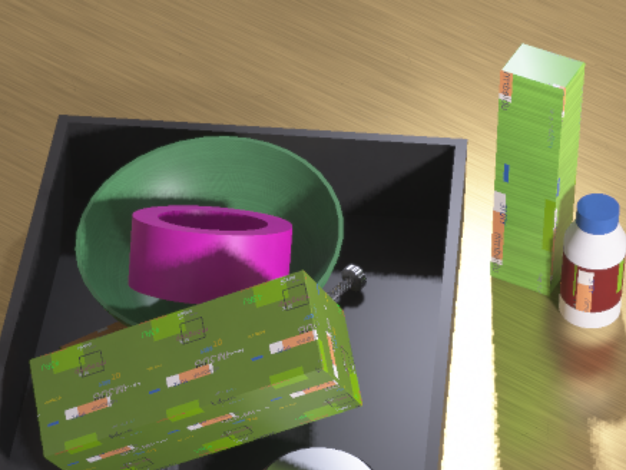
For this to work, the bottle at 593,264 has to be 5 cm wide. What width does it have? It's about 4 cm across.
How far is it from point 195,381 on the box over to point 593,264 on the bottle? Around 33 cm.
